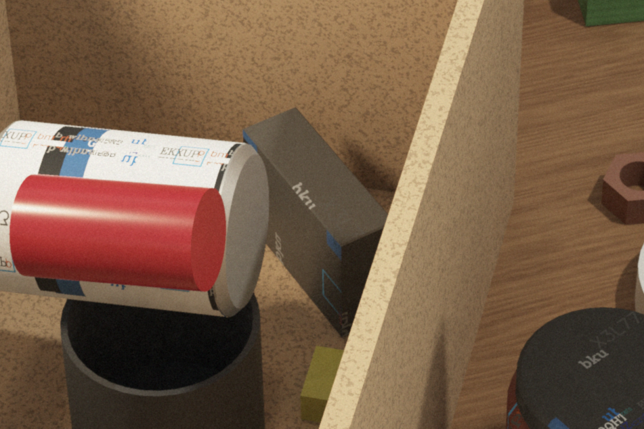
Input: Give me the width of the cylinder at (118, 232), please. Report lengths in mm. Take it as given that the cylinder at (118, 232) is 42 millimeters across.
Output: 42 millimeters
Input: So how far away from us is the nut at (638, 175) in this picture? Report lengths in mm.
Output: 1384 millimeters
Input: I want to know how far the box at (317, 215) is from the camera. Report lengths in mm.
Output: 1277 millimeters
